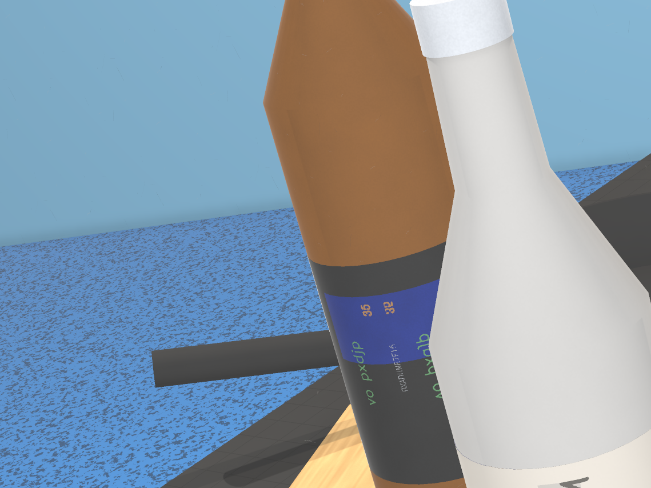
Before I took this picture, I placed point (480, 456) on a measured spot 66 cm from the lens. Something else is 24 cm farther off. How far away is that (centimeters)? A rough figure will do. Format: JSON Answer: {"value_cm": 90}
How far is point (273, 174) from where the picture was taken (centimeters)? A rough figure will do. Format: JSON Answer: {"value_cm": 456}
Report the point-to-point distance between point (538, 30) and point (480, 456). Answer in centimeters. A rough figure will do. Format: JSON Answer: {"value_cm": 352}
